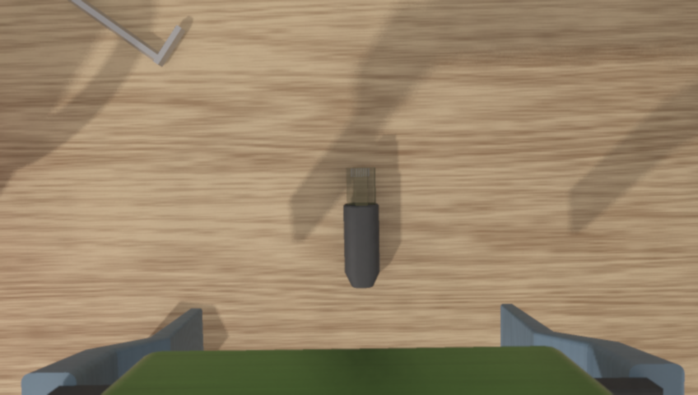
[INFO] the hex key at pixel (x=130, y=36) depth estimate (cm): 16.2
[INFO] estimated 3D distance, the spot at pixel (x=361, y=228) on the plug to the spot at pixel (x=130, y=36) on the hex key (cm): 11.8
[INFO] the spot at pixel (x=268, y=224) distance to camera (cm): 17.5
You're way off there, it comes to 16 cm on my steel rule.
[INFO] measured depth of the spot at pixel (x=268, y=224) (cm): 16
